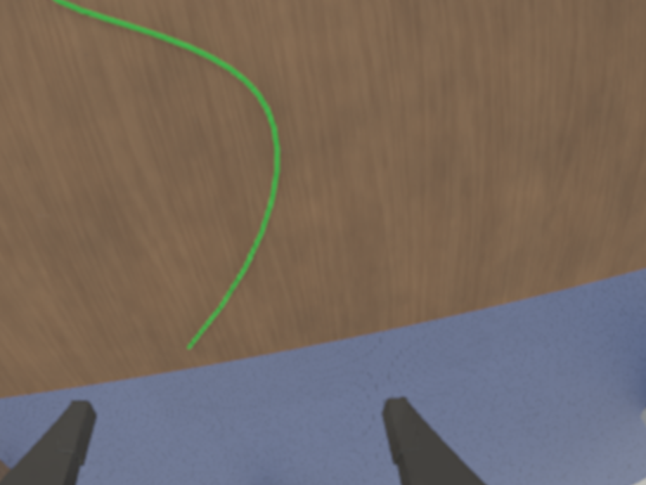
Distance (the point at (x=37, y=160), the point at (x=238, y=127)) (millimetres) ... 128
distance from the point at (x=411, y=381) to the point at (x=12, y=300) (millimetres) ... 1368
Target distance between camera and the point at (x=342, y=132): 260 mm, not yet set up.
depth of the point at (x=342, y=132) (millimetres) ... 251
